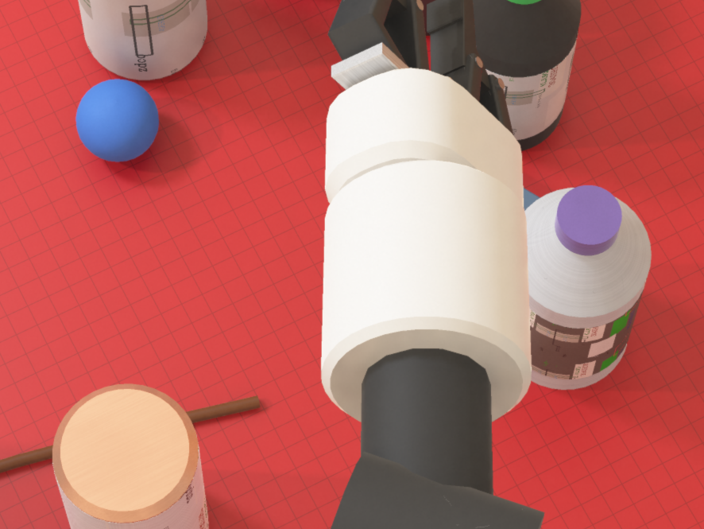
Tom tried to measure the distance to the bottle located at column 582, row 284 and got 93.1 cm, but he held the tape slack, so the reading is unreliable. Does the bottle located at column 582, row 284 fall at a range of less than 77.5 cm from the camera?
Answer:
No
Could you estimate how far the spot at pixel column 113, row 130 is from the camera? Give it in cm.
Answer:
Approx. 132.1 cm
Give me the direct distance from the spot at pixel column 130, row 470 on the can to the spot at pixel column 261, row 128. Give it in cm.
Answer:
Approx. 26.6 cm
